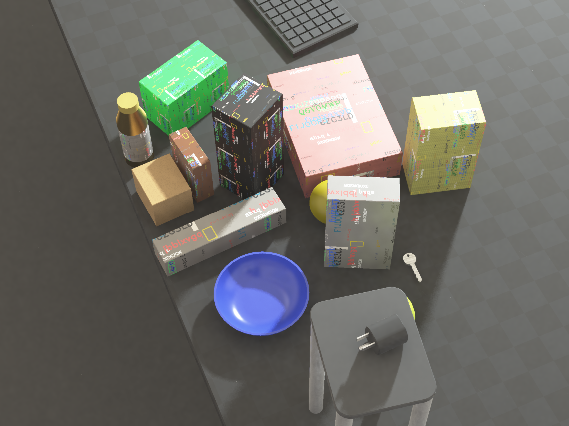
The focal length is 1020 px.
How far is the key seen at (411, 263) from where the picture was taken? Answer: Approximately 1463 mm.
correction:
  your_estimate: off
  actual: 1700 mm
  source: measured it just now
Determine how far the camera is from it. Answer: The camera is 1700 mm from the key seen at (411, 263).
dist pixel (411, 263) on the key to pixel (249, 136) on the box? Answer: Straight line: 348 mm.
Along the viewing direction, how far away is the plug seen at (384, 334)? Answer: It's 1256 mm away.
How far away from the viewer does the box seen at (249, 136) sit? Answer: It's 1612 mm away.
